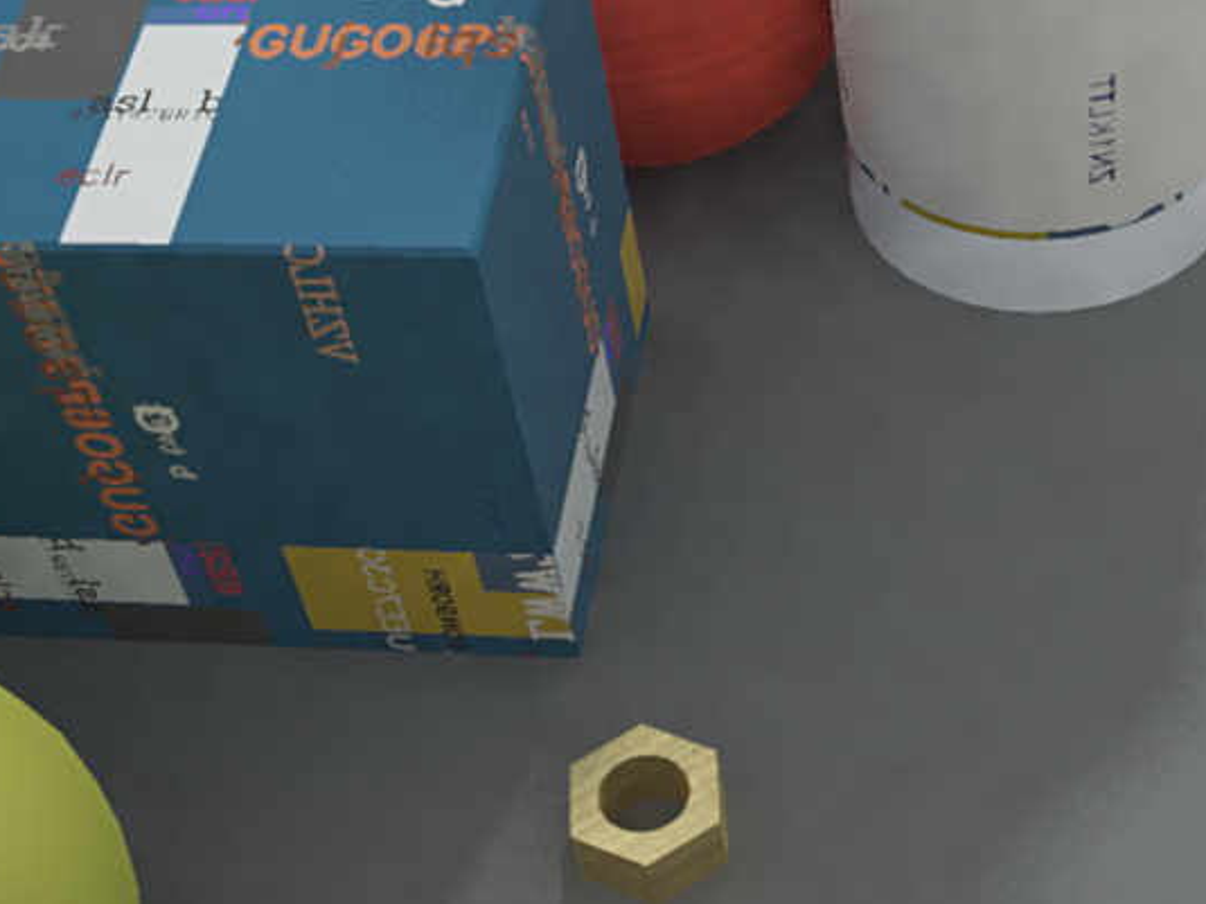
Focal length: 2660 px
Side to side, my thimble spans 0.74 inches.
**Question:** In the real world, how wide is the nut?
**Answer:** 0.8 inches.

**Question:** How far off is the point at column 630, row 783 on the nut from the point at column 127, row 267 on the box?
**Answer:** 3.7 inches.

